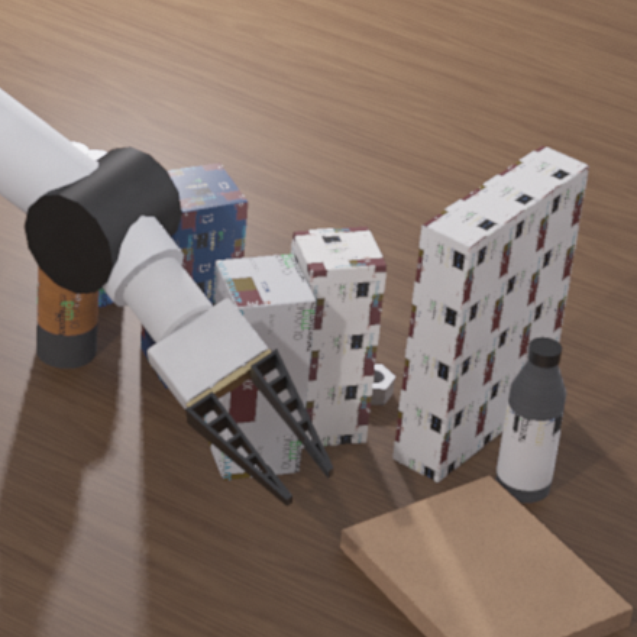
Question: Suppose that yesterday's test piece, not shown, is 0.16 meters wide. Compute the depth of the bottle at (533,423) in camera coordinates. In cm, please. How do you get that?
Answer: True span ≈ 5.1 cm
Endpoints: (505, 415), (561, 424)
Span in the image = √((561 − 505)² + (424 − 415)²) = 57 px
Focal length ≈ 2340 px
Depth = focal length × true span / span in the image = 2340 × 5.1 / 57 = 209.4 cm
